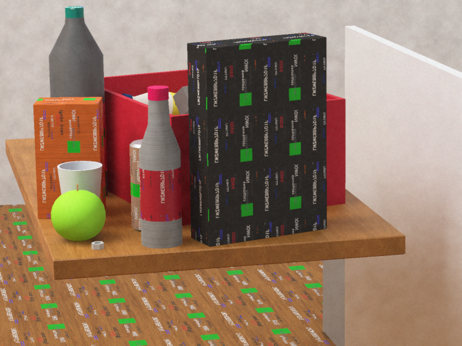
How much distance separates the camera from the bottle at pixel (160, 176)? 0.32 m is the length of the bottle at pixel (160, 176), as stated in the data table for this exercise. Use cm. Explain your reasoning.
Actual span = 32.0 cm, as given
Endpoints: (157, 85), (162, 248)
Span in the image = √((162 − 157)² + (248 − 85)²) = 163 px
Focal length ≈ 1610 px
Depth = focal length × actual span ÷ span in the image = 1610 × 32.0 ÷ 163 = 316.1 cm
